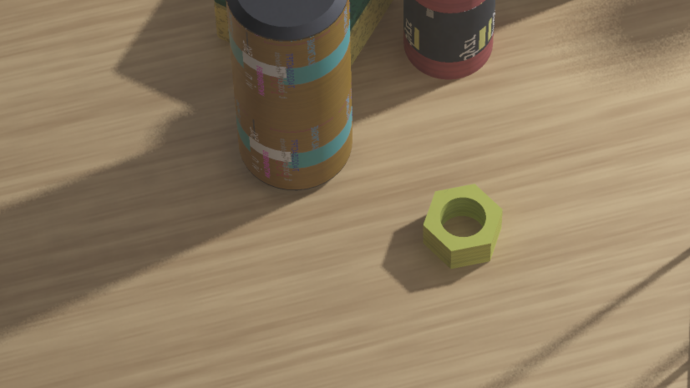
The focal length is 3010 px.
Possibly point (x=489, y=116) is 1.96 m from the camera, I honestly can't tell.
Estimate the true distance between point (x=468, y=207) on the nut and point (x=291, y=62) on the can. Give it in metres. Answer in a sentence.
The Euclidean distance from point (x=468, y=207) on the nut to point (x=291, y=62) on the can measures 0.13 m.
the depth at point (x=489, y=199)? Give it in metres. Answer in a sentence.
The camera is separated from point (x=489, y=199) by 1.37 m.
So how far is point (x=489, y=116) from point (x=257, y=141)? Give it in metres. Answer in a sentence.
The direct distance between point (x=489, y=116) and point (x=257, y=141) works out to 0.12 m.
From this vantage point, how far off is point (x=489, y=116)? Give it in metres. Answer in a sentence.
Point (x=489, y=116) is at a depth of 1.41 m.
